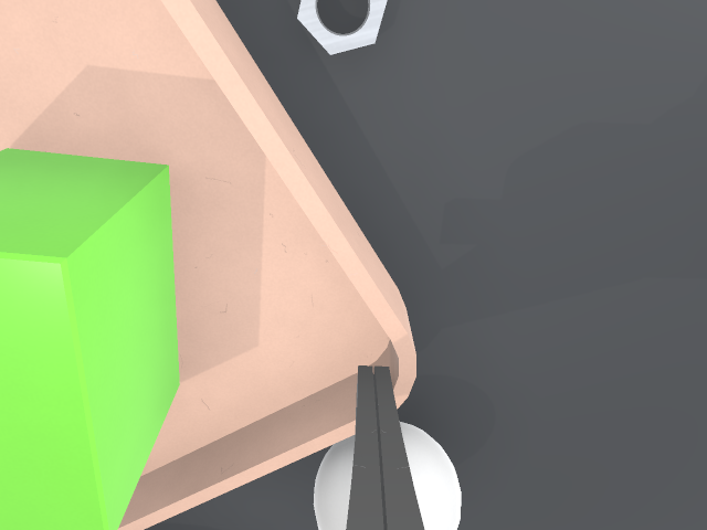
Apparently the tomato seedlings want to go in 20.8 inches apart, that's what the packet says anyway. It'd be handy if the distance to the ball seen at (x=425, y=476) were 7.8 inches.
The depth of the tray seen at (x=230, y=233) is 5.9 inches.
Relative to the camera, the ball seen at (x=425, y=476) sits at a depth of 6.1 inches.
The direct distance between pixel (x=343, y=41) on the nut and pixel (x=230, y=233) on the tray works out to 2.5 inches.
